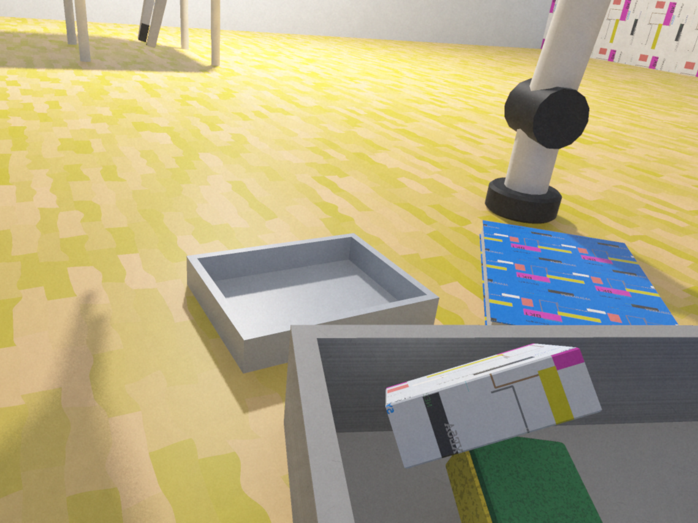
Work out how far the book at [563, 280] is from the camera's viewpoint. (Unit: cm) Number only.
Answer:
55.6
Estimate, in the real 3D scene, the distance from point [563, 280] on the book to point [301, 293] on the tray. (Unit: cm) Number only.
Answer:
25.7
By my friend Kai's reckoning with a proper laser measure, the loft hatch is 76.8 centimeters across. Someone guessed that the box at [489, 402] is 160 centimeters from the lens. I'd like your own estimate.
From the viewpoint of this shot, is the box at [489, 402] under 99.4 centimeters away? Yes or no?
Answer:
yes
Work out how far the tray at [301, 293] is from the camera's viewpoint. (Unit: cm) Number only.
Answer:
51.1
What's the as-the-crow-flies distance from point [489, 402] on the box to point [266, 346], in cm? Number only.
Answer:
20.2
